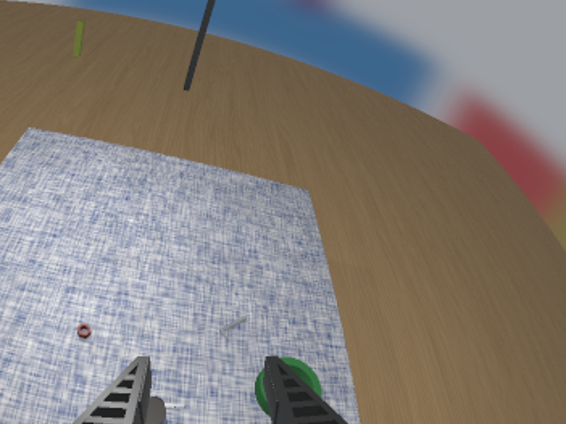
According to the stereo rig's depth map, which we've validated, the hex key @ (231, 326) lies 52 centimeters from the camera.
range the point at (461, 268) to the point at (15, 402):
215.7 centimeters
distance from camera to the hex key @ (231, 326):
52 centimeters
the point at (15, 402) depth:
31.3 centimeters
